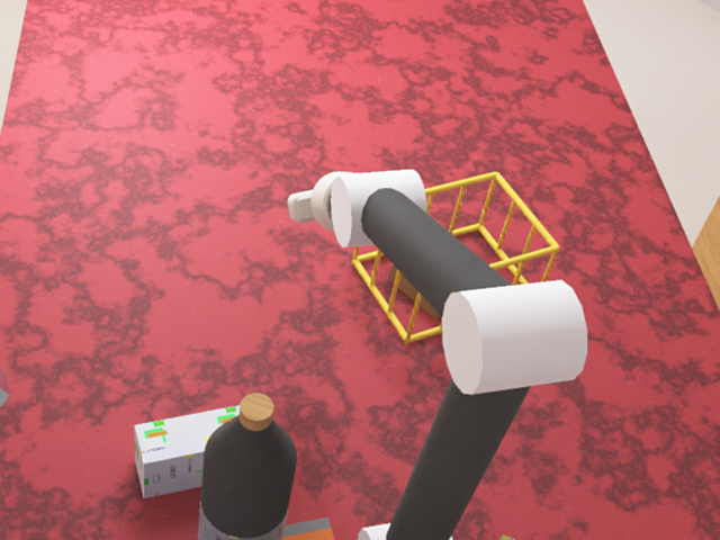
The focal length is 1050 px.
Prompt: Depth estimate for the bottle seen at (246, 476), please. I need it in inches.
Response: The depth is 37.6 inches.

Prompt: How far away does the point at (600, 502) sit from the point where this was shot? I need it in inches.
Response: The camera is 50.9 inches from the point at (600, 502).

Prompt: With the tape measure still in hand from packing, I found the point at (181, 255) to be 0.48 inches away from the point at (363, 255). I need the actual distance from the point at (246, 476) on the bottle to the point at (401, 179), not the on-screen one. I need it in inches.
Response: About 13.5 inches apart.

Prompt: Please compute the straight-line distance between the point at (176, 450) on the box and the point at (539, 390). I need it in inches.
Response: That's roughly 19.8 inches.

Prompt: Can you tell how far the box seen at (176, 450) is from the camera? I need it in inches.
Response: It's about 46 inches away.

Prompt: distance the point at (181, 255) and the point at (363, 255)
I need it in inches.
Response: Roughly 10.2 inches. The 0.48 inches figure must have the wrong number or unit.

